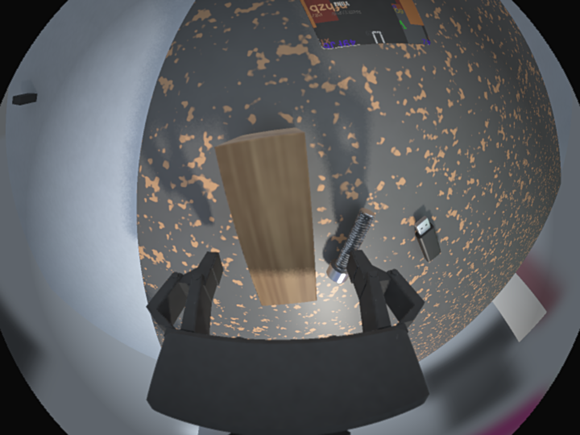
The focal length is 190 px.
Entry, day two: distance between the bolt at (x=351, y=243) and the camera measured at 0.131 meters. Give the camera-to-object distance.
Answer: 0.131 meters
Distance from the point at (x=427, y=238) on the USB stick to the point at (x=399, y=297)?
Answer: 0.077 meters
